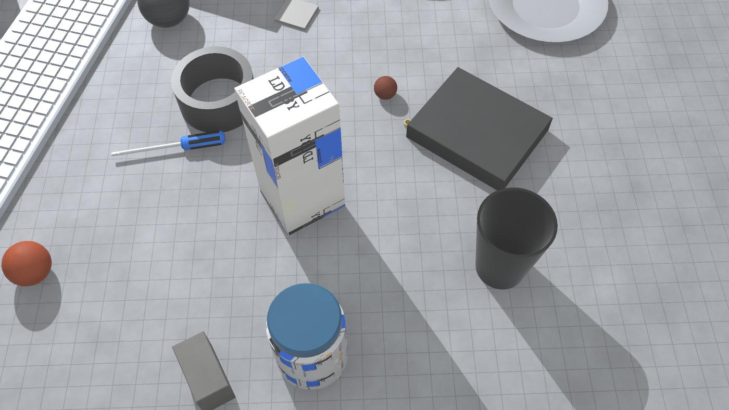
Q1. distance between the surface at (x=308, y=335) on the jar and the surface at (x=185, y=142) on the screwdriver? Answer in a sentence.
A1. I get 33.5 centimetres.

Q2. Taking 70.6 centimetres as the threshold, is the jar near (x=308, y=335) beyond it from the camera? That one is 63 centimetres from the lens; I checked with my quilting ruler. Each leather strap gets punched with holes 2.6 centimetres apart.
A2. No.

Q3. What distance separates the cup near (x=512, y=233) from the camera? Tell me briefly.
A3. 77.1 centimetres.

